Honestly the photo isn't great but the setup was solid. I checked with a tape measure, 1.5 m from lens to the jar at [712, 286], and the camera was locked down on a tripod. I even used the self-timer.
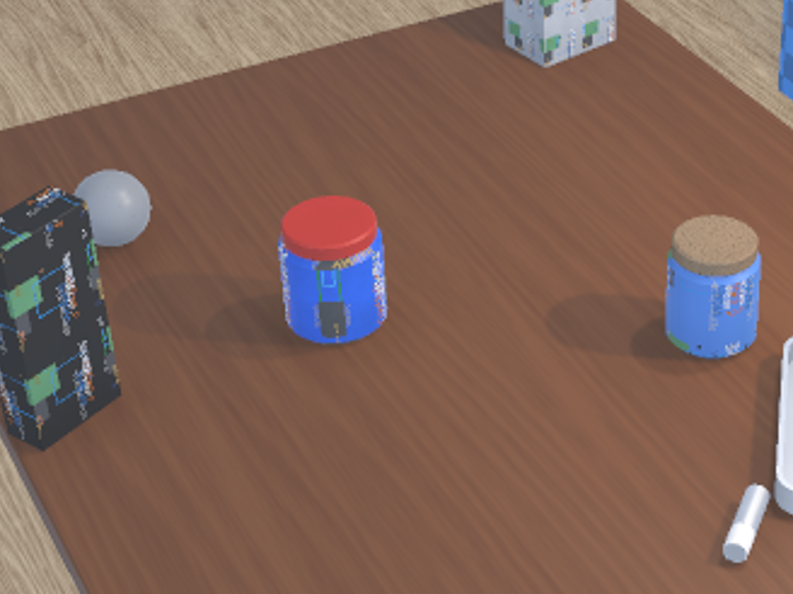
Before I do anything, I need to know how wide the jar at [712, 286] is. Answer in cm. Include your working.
Distance = 150.0 cm, as given
Endpoints: (667, 284), (759, 288)
Apparent span = sqrt((759 - 667)**2 + (288 - 284)**2) = 92 px
Focal length ~ 1870 px
Real span = distance * apparent span / focal length = 150.0 * 92 / 1870 = 7.4 cm
